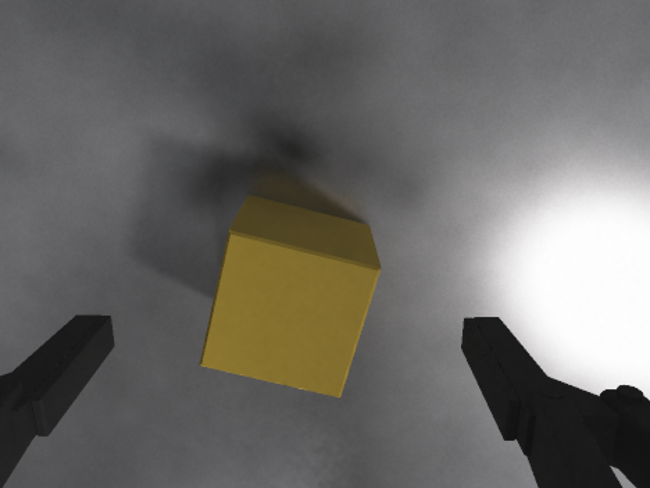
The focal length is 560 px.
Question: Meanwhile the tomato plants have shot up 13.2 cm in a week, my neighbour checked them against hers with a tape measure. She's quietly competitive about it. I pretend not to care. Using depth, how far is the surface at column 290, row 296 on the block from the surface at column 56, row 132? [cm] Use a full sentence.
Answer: The direct distance between the surface at column 290, row 296 on the block and the surface at column 56, row 132 works out to 10.8 cm.

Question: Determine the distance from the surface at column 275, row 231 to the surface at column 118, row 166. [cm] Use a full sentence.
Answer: Between the surface at column 275, row 231 and the surface at column 118, row 166, the distance is 7.2 cm.

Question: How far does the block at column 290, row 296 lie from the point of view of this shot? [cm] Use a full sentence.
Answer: The block at column 290, row 296 sits 16.9 cm from the camera.

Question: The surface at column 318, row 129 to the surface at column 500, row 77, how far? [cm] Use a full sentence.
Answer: The direct distance between the surface at column 318, row 129 and the surface at column 500, row 77 works out to 6.6 cm.

